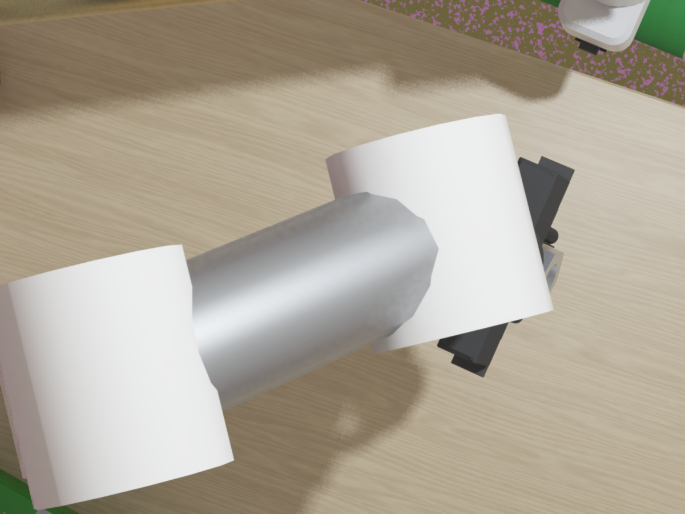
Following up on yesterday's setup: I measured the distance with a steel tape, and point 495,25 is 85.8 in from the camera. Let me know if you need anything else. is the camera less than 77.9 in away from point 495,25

No.

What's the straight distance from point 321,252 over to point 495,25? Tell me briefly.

51 in

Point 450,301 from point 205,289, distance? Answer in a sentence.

It comes to 4.3 in.

